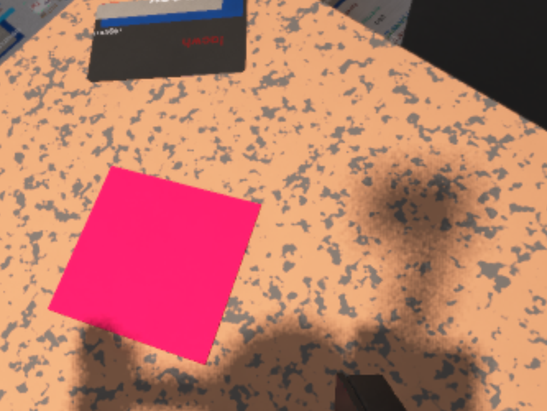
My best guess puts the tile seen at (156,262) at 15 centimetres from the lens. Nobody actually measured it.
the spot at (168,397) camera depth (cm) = 25
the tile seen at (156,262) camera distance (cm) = 28
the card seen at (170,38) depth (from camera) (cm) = 33
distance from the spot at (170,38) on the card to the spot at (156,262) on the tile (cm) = 13
